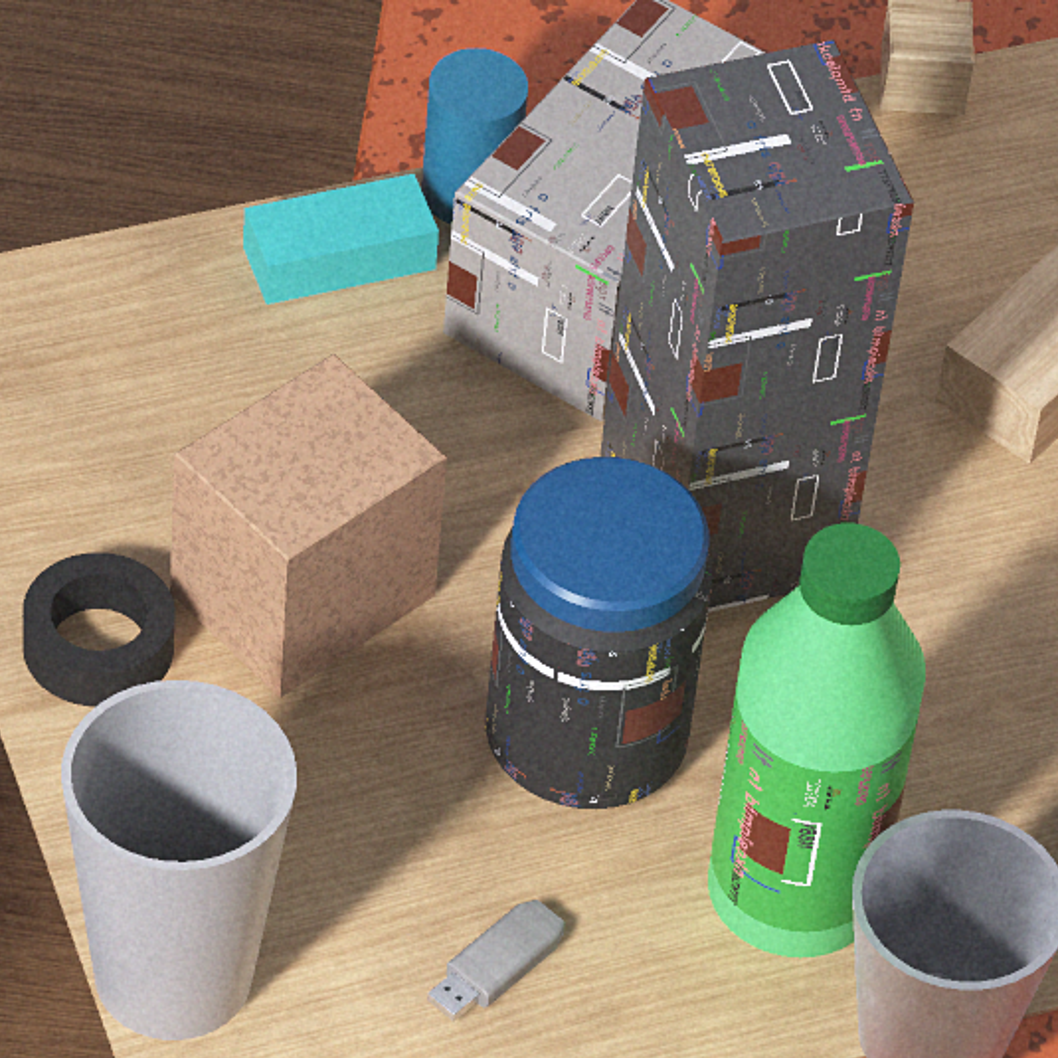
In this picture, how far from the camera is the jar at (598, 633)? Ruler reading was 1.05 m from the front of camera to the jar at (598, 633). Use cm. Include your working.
Distance: about 105.0 cm, as given
No estimate is needed, so the answer is 105.0 cm.
